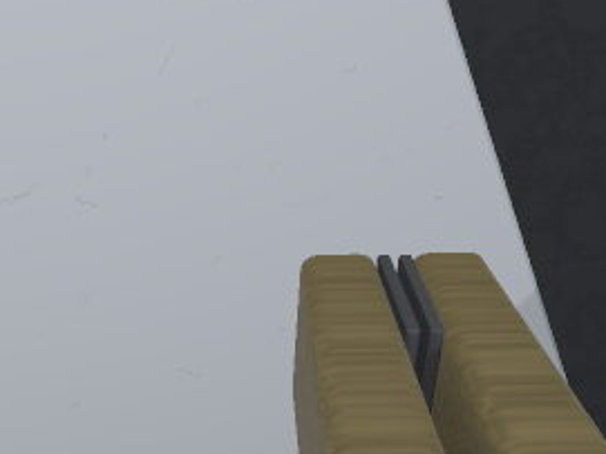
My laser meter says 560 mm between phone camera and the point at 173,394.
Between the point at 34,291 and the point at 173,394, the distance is 117 mm.
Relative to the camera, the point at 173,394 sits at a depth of 560 mm.
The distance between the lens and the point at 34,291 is 500 mm.
